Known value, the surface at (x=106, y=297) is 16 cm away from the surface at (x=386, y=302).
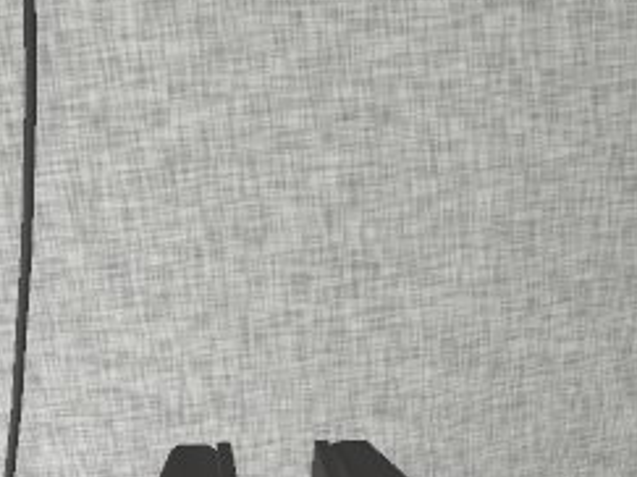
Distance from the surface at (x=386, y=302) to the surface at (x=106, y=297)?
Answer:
16 cm
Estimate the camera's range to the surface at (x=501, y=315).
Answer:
51.7 cm
